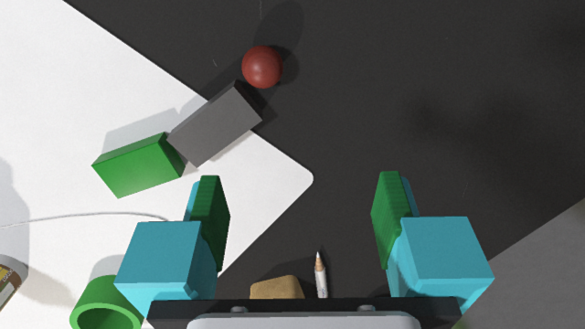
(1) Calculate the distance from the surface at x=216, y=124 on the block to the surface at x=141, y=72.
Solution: 3.7 inches
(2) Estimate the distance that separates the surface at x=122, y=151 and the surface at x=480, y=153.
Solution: 17.2 inches
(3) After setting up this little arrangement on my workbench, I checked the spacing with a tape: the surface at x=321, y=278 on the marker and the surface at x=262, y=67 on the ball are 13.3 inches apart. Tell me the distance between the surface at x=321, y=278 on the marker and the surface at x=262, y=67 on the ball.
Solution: 13.3 inches
